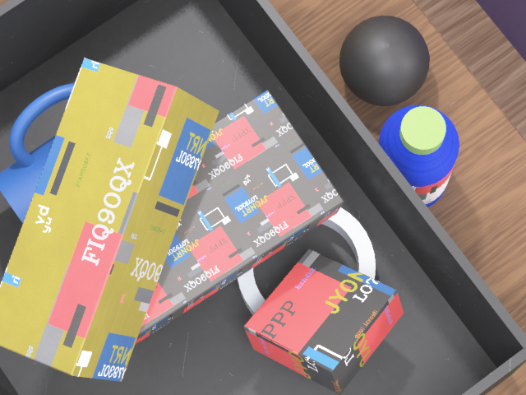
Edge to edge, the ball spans 6.5 cm.
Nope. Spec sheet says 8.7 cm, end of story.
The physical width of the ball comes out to 8.7 cm.
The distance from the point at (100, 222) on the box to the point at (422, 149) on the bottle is 29.3 cm.
